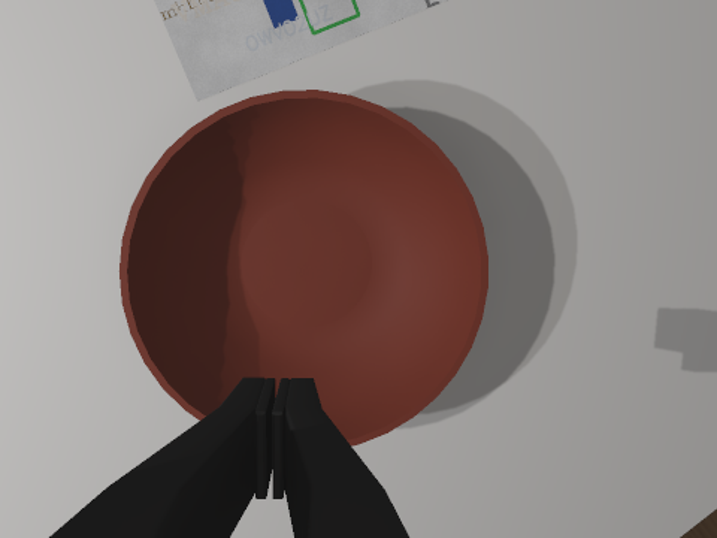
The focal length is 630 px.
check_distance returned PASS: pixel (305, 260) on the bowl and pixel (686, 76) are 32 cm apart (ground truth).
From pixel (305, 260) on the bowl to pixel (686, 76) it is 32 cm.
